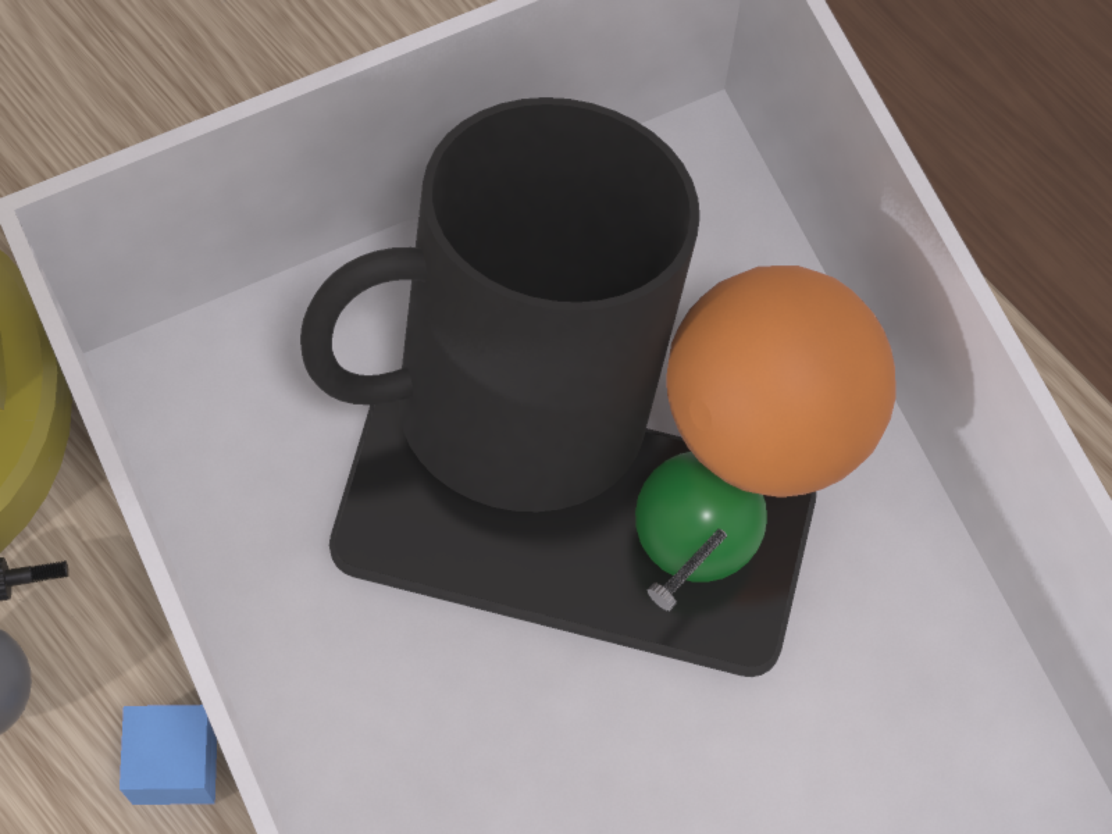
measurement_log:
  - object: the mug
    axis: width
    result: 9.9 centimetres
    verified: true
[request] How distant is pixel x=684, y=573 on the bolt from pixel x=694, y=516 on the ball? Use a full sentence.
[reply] As the crow flies, pixel x=694, y=516 on the ball to pixel x=684, y=573 on the bolt is 1.5 centimetres.
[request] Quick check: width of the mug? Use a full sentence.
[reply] For the mug, the width is 9.9 centimetres.
